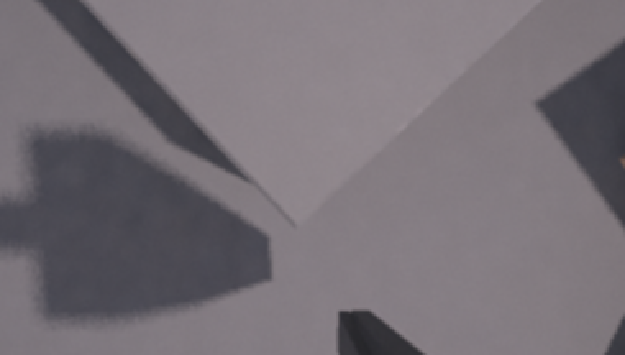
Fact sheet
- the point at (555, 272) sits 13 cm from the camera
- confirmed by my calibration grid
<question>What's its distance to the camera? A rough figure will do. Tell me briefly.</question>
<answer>That's given as 13 cm.</answer>
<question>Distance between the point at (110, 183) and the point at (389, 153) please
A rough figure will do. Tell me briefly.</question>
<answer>Straight line: 5 cm.</answer>
